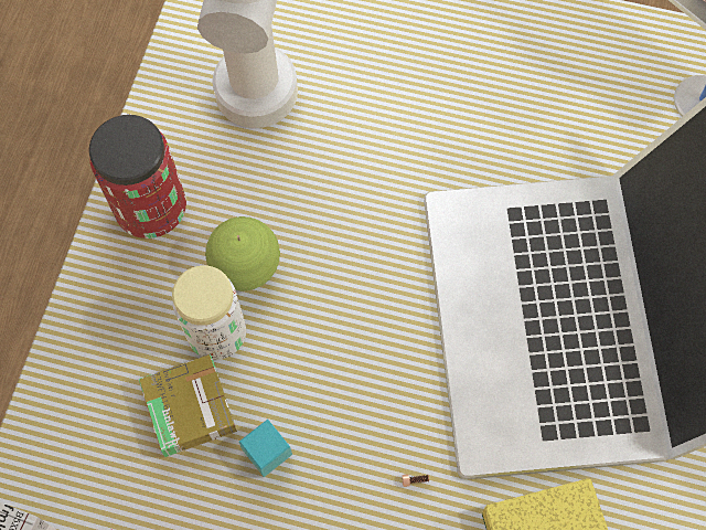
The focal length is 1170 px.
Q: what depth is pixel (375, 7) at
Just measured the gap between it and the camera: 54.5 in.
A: 54.5 in.
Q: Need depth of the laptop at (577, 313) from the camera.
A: Roughly 48.1 in.
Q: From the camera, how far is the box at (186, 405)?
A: Roughly 46.3 in.
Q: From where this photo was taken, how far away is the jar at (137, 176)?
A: Roughly 45.1 in.
